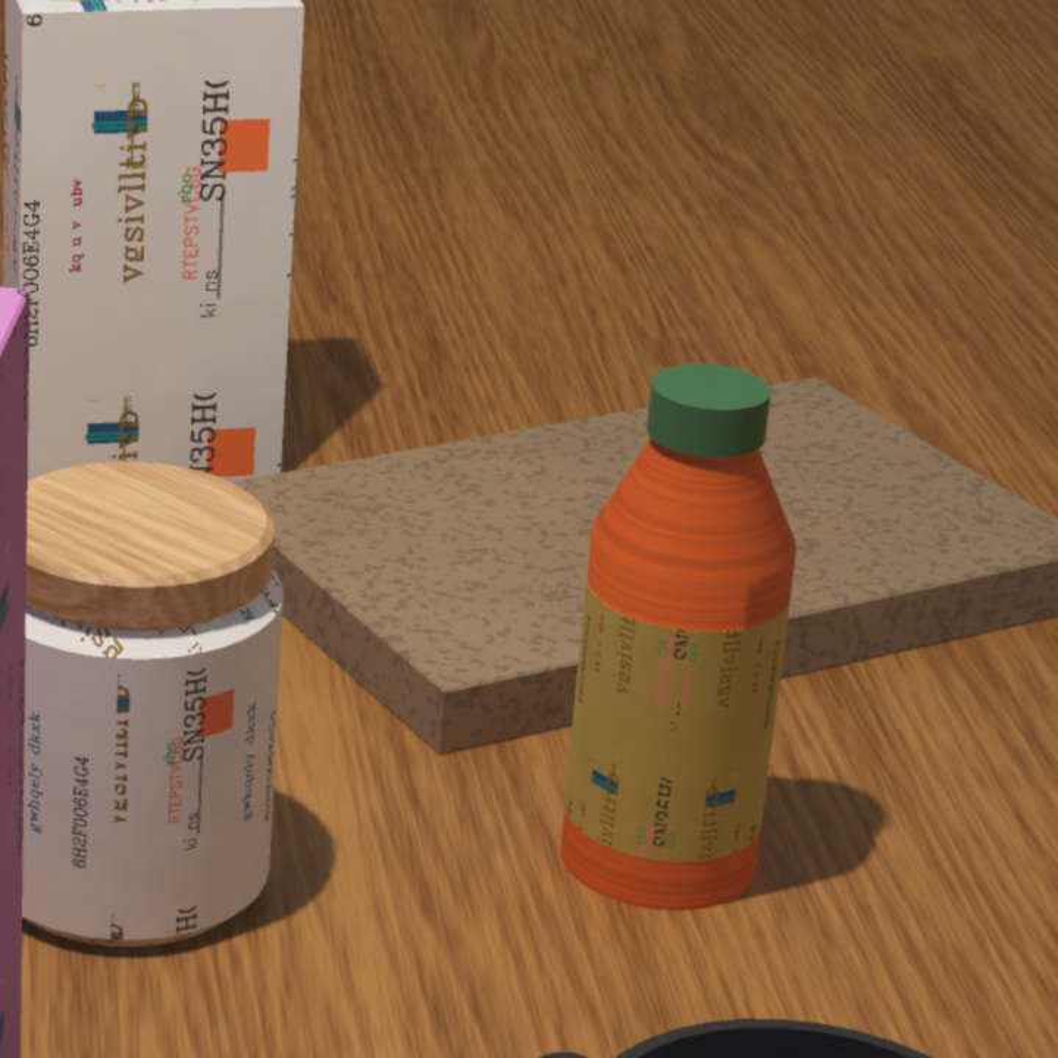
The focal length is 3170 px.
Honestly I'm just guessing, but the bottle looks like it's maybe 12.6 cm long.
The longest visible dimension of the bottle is 14.5 cm.
